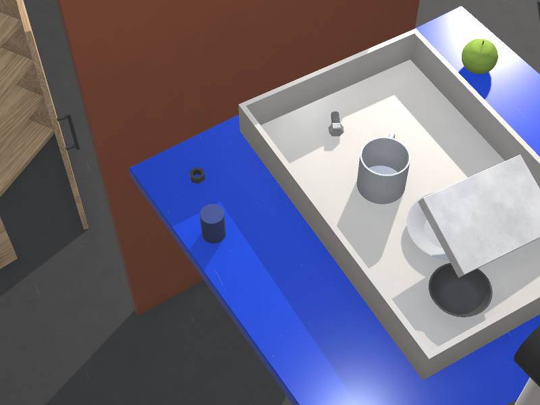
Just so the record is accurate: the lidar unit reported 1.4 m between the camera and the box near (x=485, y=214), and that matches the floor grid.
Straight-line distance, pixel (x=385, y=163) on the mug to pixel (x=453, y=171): 0.1 m.
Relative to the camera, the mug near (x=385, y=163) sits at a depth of 1.5 m.
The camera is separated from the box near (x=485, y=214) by 1.4 m.
